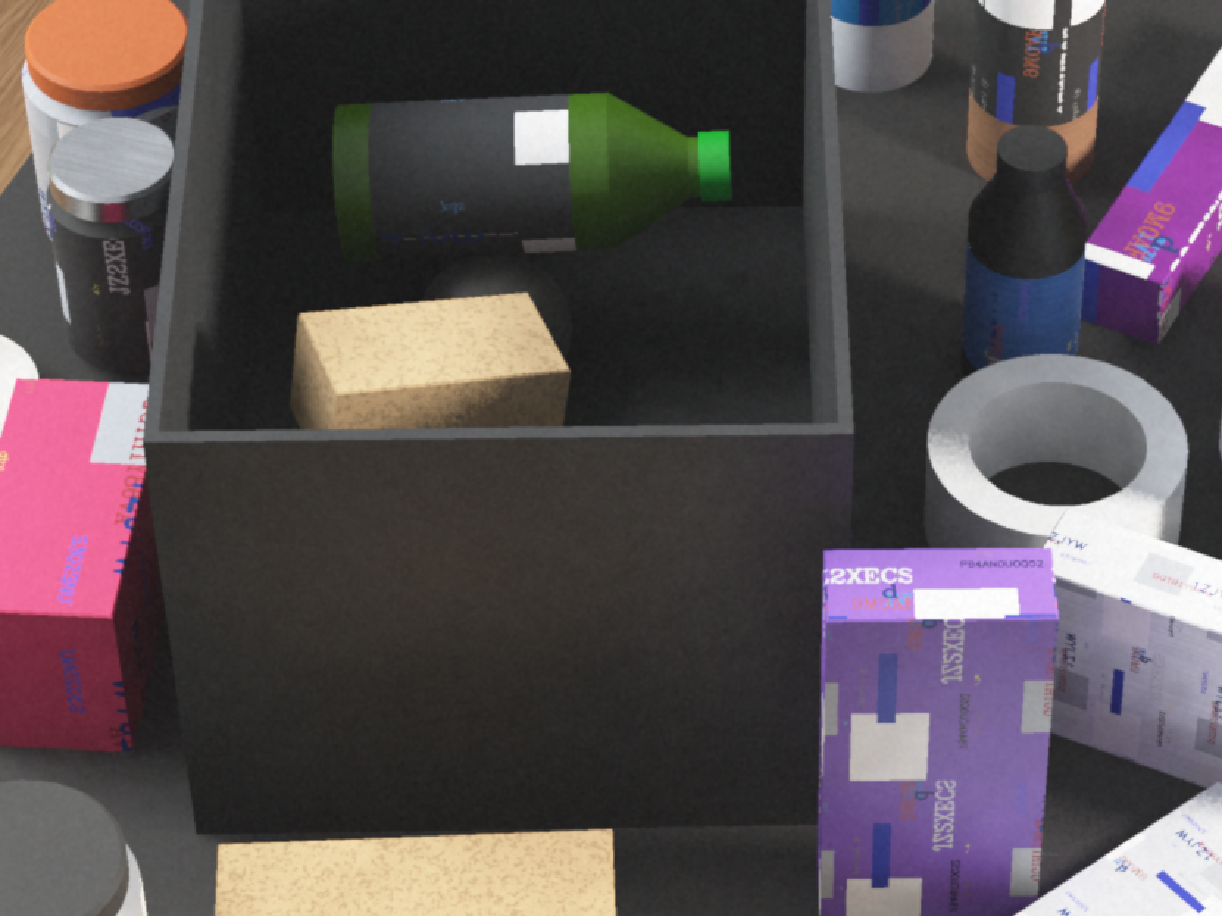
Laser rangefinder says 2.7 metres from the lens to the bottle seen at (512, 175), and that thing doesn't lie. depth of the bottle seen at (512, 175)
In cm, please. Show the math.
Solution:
Distance ≈ 270.0 cm (from the question)
So the depth is 270.0 cm.
